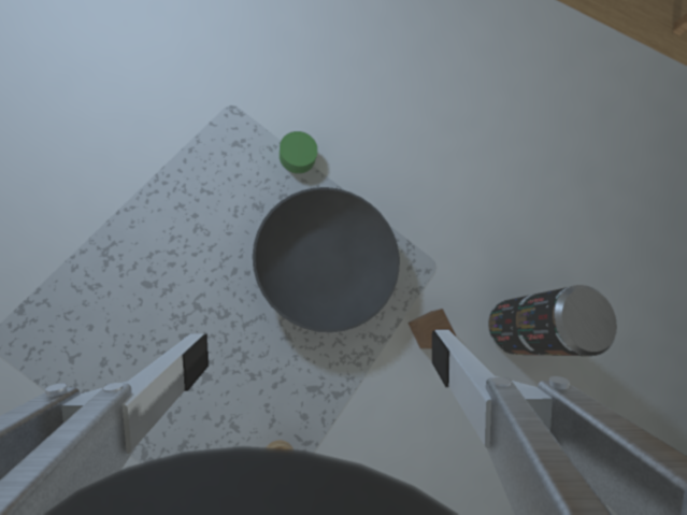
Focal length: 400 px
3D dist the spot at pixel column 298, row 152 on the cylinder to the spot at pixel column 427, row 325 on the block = 9.6 inches
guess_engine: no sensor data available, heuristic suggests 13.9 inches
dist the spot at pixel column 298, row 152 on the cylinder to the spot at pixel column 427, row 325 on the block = 9.6 inches
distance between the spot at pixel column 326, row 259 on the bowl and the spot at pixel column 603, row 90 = 20 inches
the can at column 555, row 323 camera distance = 14.4 inches
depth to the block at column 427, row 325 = 16.9 inches
